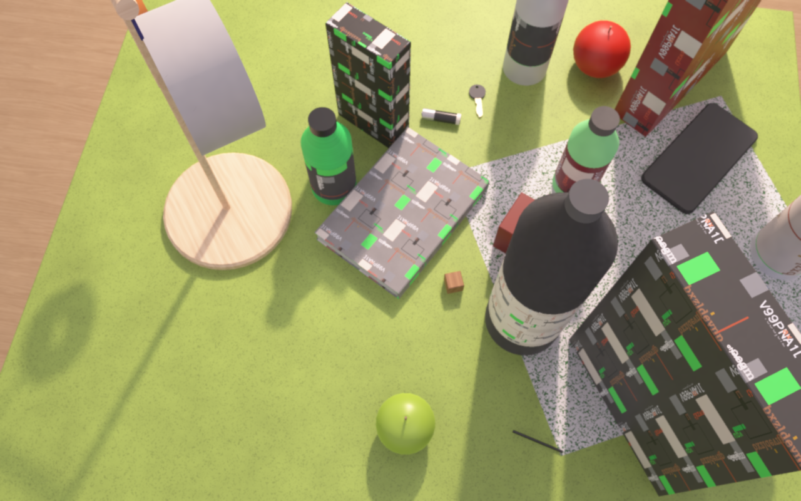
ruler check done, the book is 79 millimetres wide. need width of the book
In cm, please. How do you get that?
Real span = 7.9 cm, as given
So the width is 7.9 cm.
